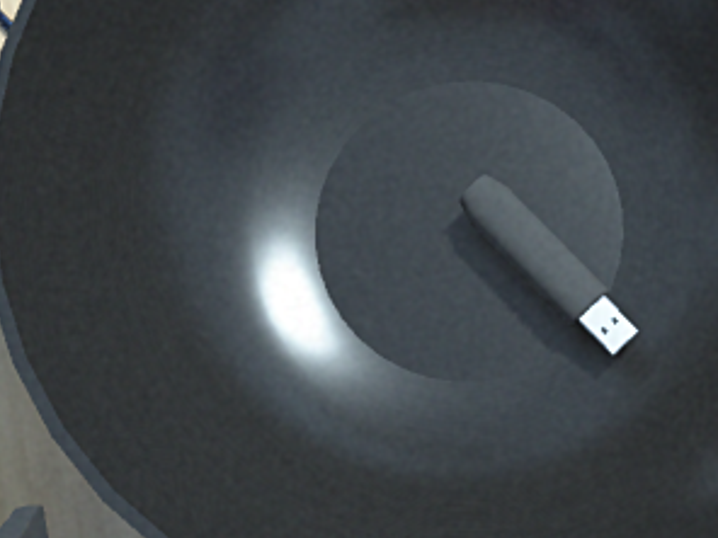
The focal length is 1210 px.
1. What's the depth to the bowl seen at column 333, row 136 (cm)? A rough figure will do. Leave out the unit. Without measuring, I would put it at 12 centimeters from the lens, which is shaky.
32
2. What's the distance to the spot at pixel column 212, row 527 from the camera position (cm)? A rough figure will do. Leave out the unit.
25
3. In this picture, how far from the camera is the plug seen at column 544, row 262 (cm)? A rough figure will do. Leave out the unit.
29
